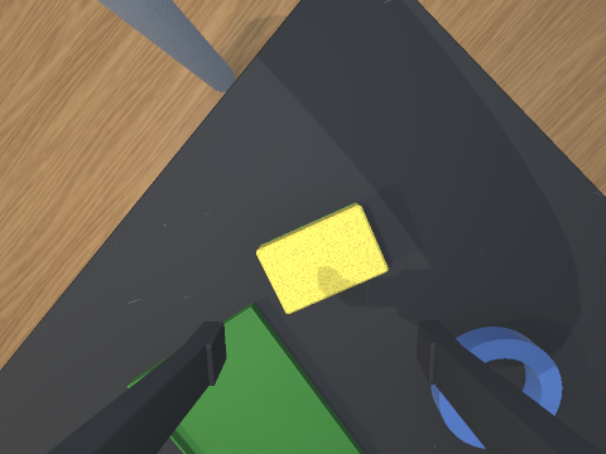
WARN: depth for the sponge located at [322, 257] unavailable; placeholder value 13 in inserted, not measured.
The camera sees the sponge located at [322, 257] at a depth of 11.3 in.
